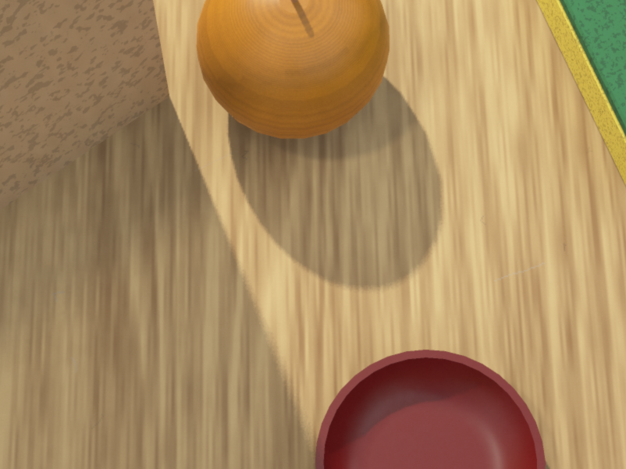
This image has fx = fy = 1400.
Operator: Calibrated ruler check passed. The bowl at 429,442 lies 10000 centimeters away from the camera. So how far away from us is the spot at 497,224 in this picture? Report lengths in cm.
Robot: 55.4 centimeters
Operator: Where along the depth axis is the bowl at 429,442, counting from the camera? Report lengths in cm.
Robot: About 52.2 centimeters, going by the photo. Is 10000 centimeters a typo?
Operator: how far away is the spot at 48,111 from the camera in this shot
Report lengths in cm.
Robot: 50.8 centimeters
